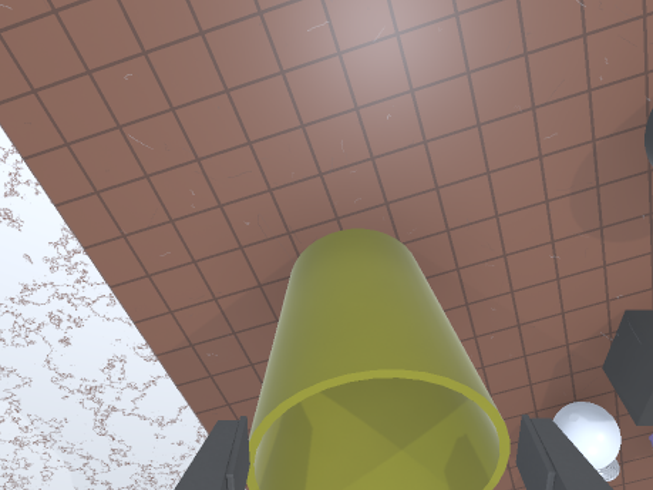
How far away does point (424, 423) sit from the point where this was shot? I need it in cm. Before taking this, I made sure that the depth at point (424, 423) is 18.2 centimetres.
The distance from the camera to point (424, 423) is 18.2 centimetres.
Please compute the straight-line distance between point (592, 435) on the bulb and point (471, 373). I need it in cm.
Straight-line distance, point (592, 435) on the bulb to point (471, 373): 11.6 centimetres.
